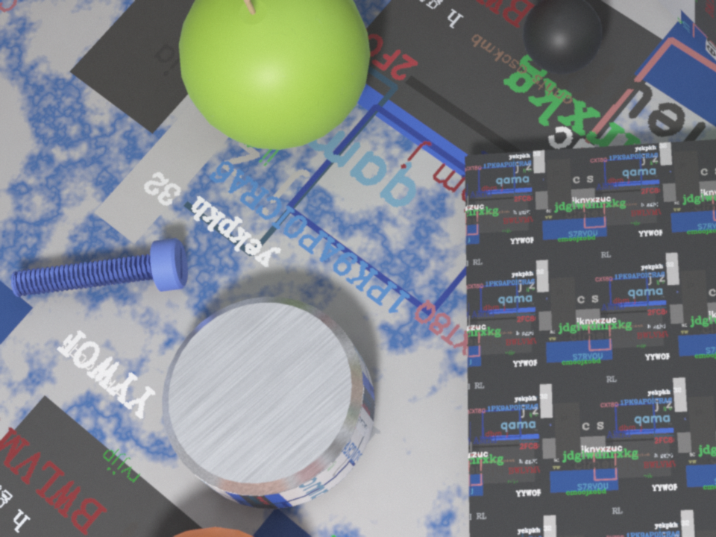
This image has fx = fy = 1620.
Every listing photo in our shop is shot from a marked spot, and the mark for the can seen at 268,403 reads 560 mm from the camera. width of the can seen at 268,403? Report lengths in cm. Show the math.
Depth ≈ 56.0 cm, as given
Edge pixels: (195, 328), (344, 477)
Size in pixels = √((344 − 195)² + (477 − 328)²) = 211 px
Real size = depth × size in pixels / focal length = 56.0 × 211 / 1620 = 7.3 cm
